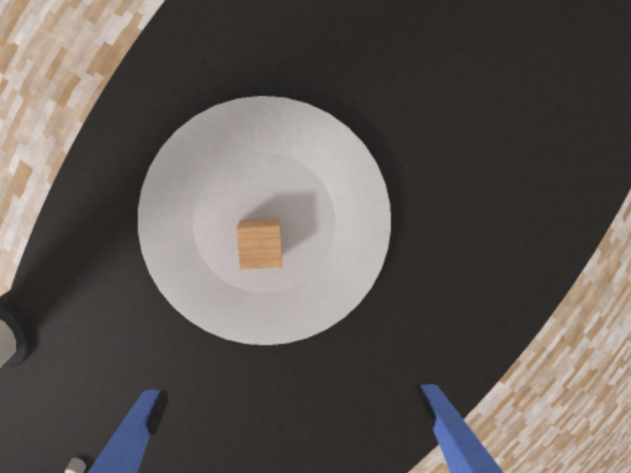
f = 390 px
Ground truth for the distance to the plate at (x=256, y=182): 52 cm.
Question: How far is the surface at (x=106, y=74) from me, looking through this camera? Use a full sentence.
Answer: The camera is separated from the surface at (x=106, y=74) by 143.9 cm.

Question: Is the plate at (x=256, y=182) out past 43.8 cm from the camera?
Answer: Yes.

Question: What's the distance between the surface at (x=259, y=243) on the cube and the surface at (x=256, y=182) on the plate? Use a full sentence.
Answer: The surface at (x=259, y=243) on the cube and the surface at (x=256, y=182) on the plate are 9 cm apart.

